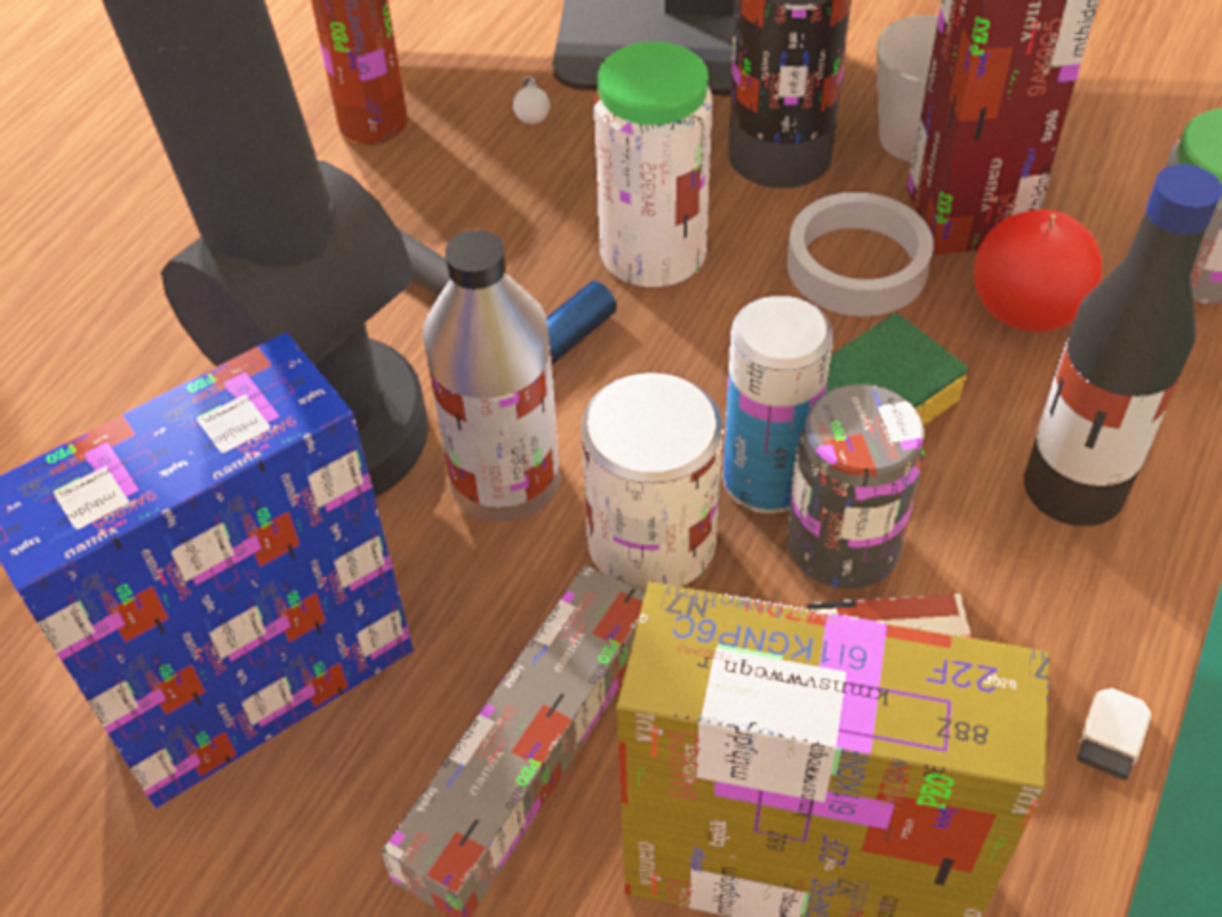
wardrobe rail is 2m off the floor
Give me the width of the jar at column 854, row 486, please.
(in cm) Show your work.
Depth: about 74.7 cm
Edge pixels: (794, 476), (913, 496)
Span in the image = sqrt((913 - 794)^2 + (496 - 476)^2) = 121 px
Focal length: about 1420 px
Actual span = depth * span in the image / focal length = 74.7 * 121 / 1420 = 6.4 cm
